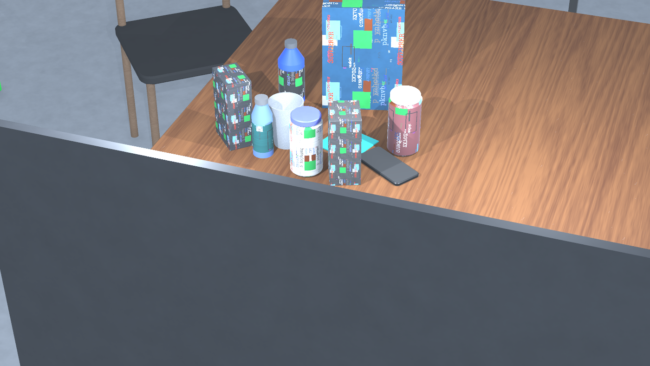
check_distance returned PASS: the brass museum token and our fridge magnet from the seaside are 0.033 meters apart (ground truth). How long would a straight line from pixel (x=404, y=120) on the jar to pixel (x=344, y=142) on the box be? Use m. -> Estimated: 0.18 meters.
